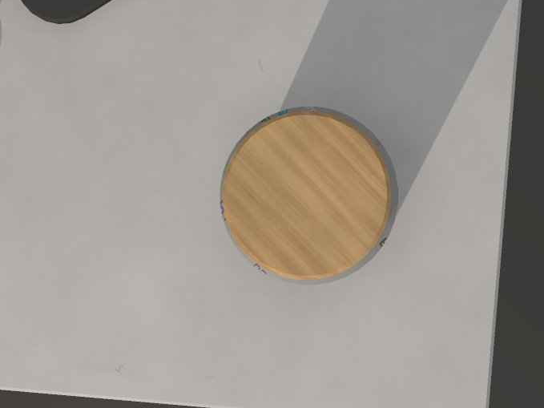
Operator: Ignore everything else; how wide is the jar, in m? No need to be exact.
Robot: approx. 0.09 m
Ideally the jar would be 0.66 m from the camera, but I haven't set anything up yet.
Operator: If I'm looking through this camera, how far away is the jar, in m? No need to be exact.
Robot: approx. 0.64 m
